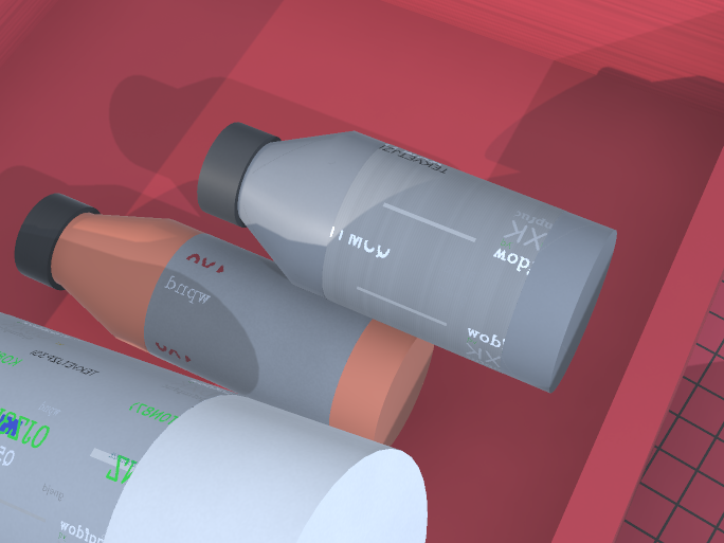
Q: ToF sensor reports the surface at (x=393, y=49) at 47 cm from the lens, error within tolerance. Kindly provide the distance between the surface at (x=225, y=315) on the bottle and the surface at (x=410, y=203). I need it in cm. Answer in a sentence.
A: The straight-line distance between the surface at (x=225, y=315) on the bottle and the surface at (x=410, y=203) is 7.1 cm.
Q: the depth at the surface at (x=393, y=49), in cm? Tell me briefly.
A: The surface at (x=393, y=49) is at a depth of 47 cm.
